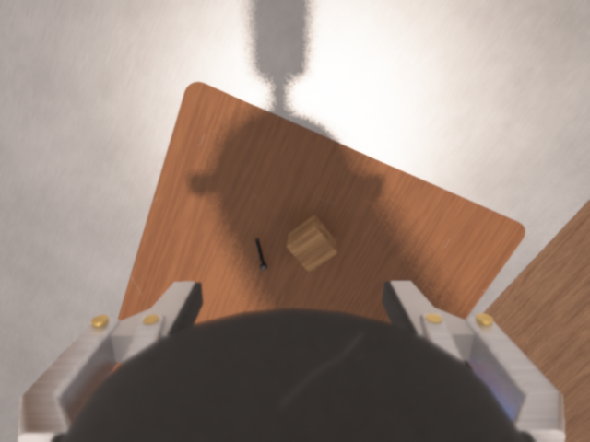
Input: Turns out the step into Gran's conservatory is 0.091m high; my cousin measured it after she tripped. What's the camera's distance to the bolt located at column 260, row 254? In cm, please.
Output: Depth: 30 centimetres.
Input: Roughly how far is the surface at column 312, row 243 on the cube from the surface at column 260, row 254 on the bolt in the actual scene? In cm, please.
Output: 5.4 centimetres
